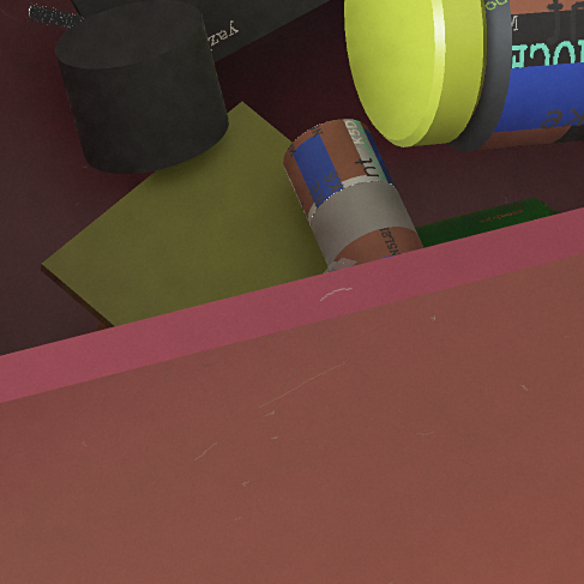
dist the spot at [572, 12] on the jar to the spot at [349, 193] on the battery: 8.2 cm
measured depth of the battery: 97.5 cm
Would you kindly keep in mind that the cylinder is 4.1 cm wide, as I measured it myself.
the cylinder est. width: 4.1 cm
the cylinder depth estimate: 98.4 cm
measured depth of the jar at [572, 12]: 94.4 cm
